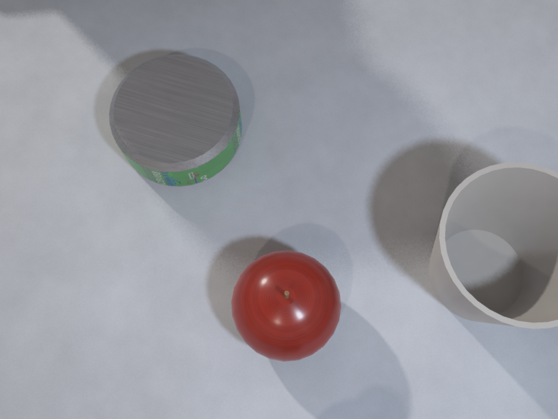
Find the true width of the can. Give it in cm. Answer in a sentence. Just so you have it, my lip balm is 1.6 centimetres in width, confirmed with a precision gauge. The width of the can is 8.3 centimetres.
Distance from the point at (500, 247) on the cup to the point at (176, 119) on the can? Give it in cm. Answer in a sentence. The Euclidean distance from the point at (176, 119) on the can to the point at (500, 247) on the cup measures 22.5 centimetres.
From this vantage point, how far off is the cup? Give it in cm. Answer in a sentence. The camera depth at the cup is 38 centimetres.
